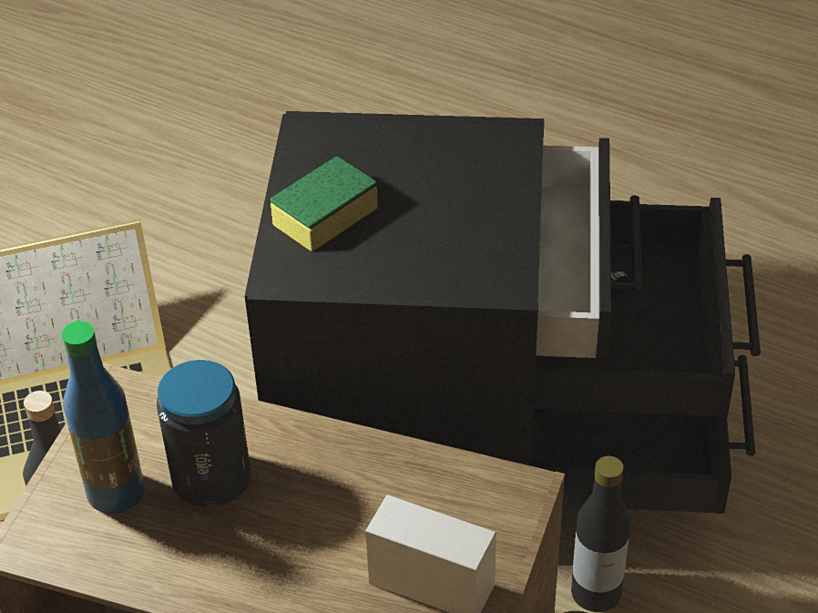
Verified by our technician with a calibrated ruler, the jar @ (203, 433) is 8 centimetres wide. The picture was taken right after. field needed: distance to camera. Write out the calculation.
Actual size = 8.0 cm, as given
Endpoints: (163, 441), (243, 425)
Apparent size = √((243 − 163)² + (441 − 425)²) = 82 px
Focal length ≈ 1630 px
Depth = focal length × actual size / apparent size = 1630 × 8.0 / 82 = 159.0 cm
